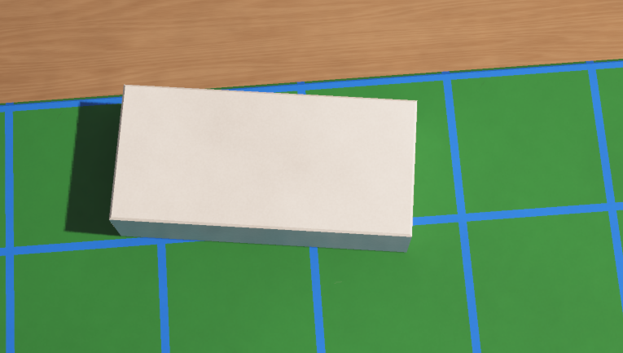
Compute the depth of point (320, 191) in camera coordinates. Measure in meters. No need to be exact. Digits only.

0.42

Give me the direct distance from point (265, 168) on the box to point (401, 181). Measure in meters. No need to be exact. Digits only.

0.05

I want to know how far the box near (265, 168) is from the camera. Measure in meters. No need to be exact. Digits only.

0.42

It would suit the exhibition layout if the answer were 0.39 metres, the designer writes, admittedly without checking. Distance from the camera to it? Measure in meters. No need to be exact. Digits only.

0.42

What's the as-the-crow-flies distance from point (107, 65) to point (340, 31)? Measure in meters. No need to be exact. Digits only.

0.27

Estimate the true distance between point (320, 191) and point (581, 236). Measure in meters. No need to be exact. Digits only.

0.1

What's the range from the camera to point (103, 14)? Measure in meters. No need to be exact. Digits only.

1.38

